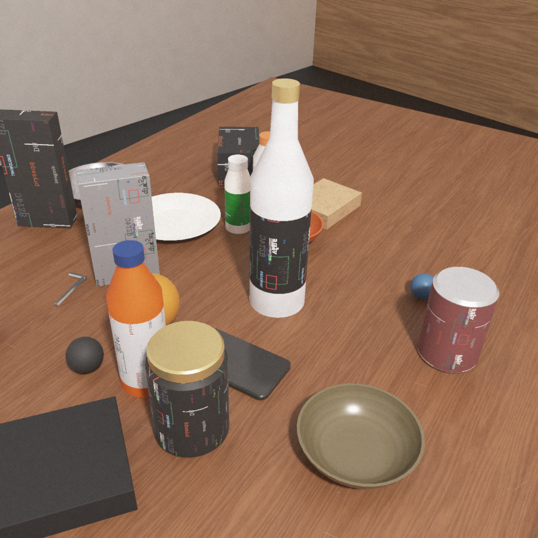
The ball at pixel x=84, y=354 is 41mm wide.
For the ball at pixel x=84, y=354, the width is 41mm.
